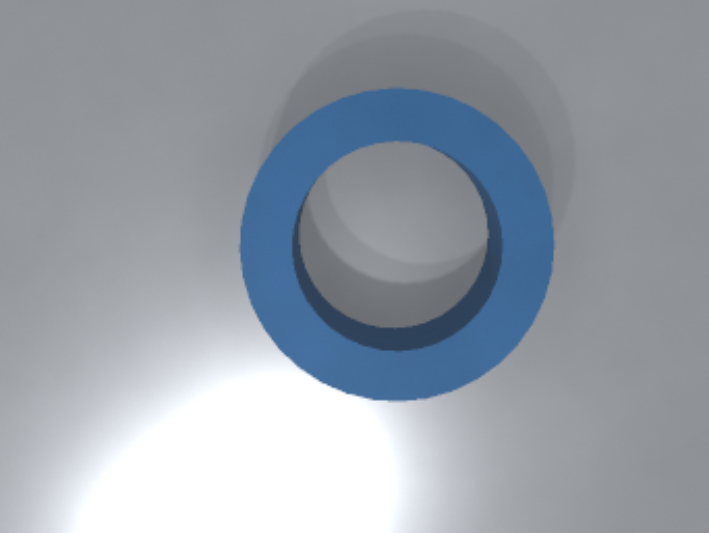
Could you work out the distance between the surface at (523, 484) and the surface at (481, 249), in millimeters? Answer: 100 mm
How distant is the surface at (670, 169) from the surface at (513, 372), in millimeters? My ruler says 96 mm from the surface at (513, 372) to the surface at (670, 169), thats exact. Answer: 96 mm
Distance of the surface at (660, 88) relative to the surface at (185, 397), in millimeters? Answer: 211 mm
